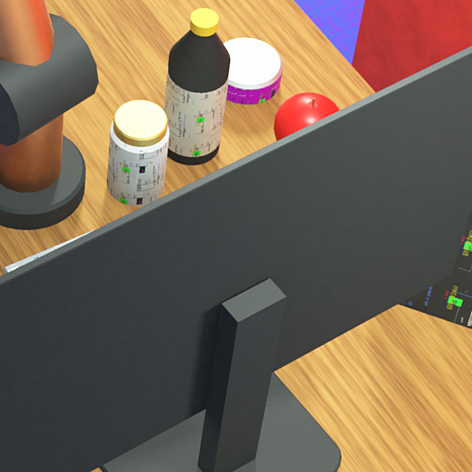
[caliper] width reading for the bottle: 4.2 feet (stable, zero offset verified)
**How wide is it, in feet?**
That 4.2 feet doesn't fit this picture. I'd estimate 0.2 feet.

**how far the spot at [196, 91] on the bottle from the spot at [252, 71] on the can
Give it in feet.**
Approximately 0.6 feet.

